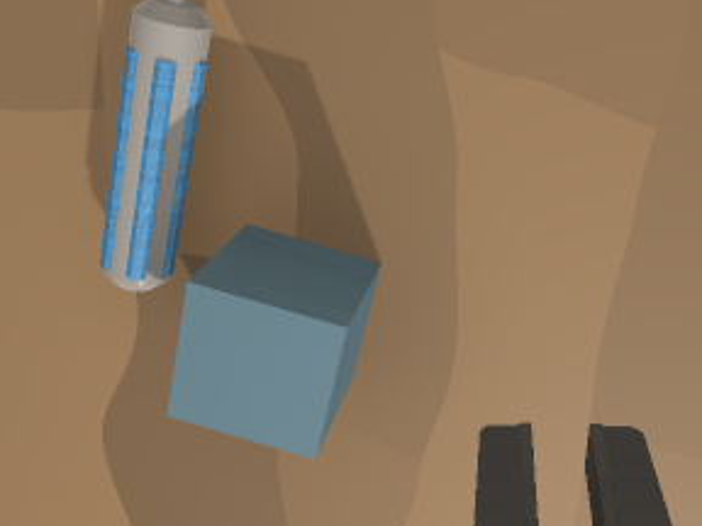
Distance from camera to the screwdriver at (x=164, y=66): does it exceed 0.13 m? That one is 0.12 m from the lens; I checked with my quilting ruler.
nope
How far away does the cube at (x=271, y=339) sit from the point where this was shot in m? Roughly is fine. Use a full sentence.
Relative to the camera, the cube at (x=271, y=339) sits at a depth of 0.12 m.
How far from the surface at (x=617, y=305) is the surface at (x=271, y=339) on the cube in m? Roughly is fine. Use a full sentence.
The vector from the surface at (x=271, y=339) on the cube to the surface at (x=617, y=305) has a length of 0.06 m.
